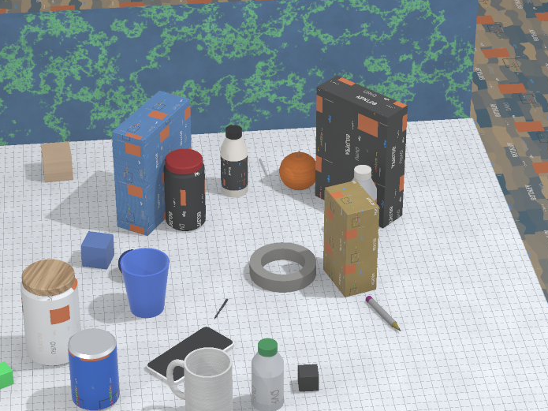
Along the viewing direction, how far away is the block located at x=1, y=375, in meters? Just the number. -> 2.77
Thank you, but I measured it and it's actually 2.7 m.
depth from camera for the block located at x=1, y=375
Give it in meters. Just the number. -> 2.7
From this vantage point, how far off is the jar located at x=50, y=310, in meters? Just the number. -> 2.69
